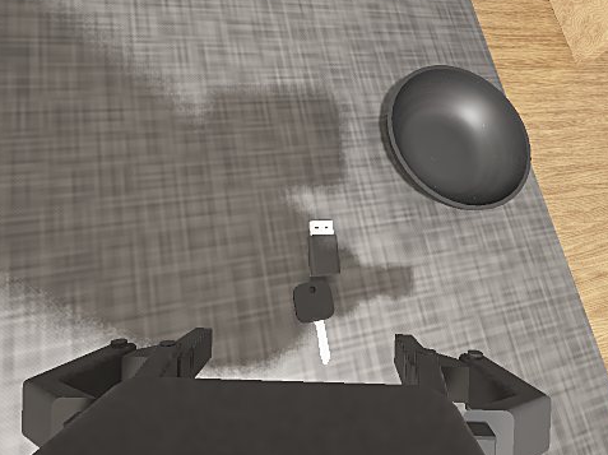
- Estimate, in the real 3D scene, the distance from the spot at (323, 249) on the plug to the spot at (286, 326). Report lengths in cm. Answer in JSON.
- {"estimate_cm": 4.9}
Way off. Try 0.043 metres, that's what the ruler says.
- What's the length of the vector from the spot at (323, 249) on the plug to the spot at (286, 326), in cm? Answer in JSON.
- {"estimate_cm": 4.3}
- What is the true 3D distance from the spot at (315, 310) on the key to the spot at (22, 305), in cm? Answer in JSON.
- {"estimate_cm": 12.9}
